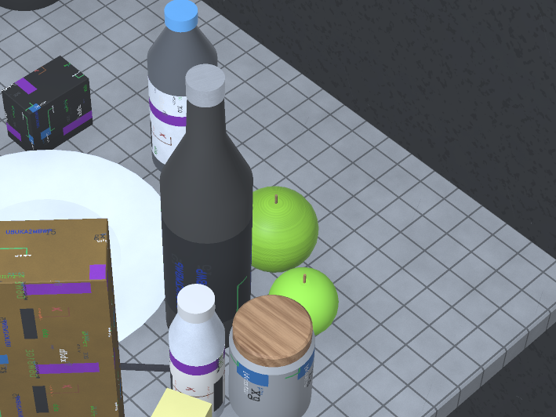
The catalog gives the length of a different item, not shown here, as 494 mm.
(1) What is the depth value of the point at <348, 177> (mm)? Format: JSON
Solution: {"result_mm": 1522}
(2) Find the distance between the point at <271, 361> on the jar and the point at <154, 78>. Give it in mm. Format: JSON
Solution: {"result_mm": 318}
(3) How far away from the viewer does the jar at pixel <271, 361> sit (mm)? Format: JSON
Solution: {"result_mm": 1254}
